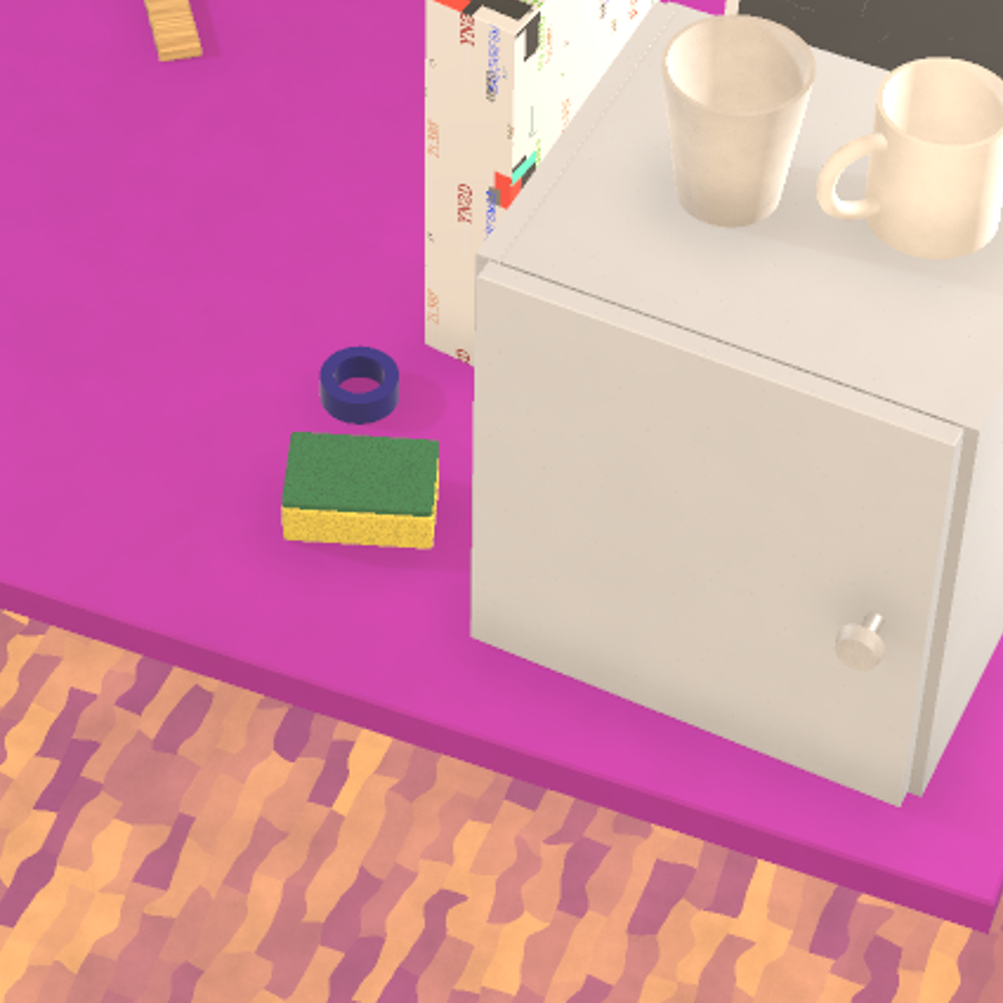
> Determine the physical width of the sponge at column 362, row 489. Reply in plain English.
About 0.07 m.
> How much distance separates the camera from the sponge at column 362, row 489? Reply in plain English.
Roughly 2.11 m from the viewpoint.
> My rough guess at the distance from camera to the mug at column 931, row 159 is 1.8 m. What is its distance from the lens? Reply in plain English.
1.82 m from the camera.
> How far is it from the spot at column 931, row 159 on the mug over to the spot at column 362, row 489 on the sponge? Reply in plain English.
About 0.46 m, straight-line.
